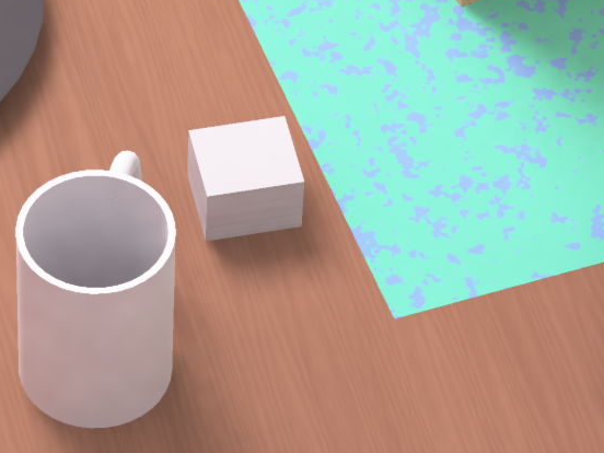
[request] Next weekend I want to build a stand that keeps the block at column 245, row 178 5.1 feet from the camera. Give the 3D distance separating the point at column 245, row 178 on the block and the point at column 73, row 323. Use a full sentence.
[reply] The vector from the point at column 245, row 178 on the block to the point at column 73, row 323 has a length of 0.5 feet.
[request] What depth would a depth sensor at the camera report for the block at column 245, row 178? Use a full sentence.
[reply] The depth at the block at column 245, row 178 is 6.2 feet.
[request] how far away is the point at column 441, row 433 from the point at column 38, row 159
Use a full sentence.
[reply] The 3D distance between the point at column 38, row 159 and the point at column 441, row 433 comes to 0.8 feet.
